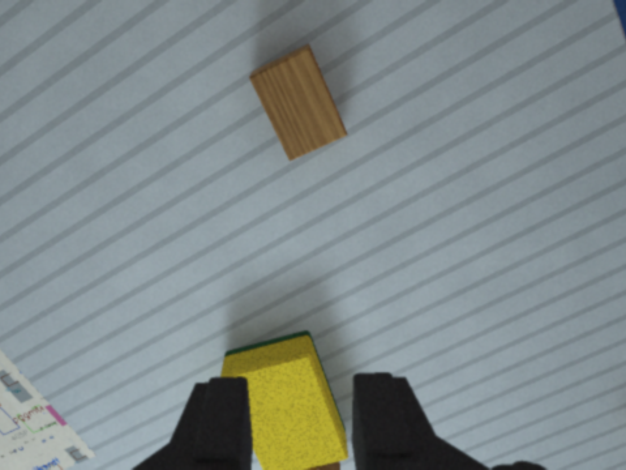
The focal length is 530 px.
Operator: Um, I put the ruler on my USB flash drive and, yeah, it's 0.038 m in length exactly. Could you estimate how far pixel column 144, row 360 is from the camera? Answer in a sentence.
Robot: It's 0.408 m away.
